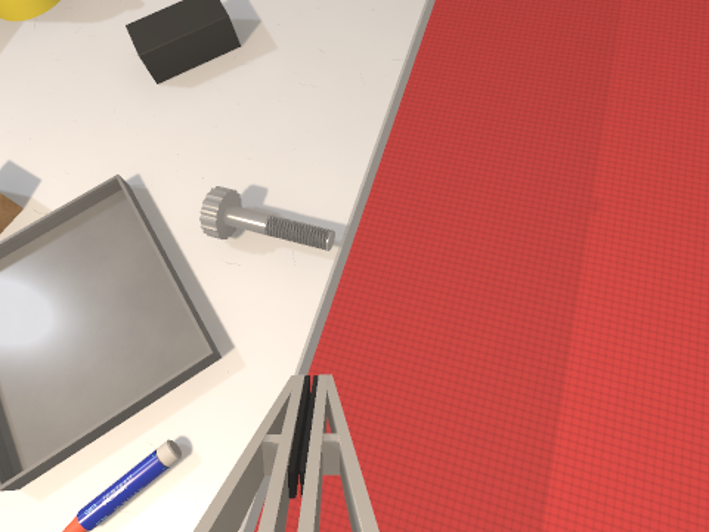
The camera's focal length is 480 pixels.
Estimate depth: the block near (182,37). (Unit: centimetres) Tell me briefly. Depth: 41.4cm.
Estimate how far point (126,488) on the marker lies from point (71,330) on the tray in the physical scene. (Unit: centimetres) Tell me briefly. Around 12.6cm.
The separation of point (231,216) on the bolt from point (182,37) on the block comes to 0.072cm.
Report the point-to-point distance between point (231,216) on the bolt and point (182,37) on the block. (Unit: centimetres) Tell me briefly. Roughly 18.5cm. The 0.072cm figure must have the wrong number or unit.
